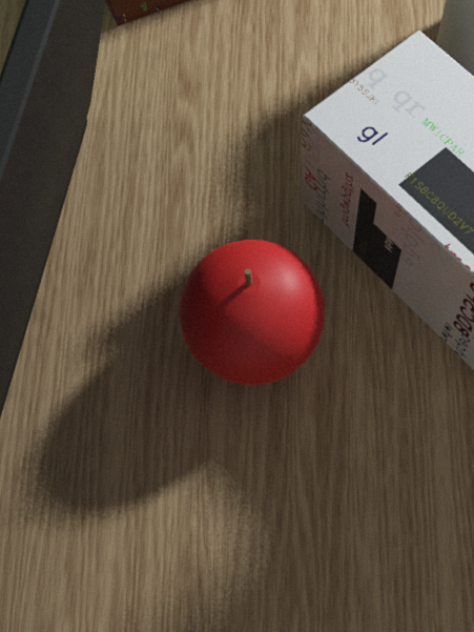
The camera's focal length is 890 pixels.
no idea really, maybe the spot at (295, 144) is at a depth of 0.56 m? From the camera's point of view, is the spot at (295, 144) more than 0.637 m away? no
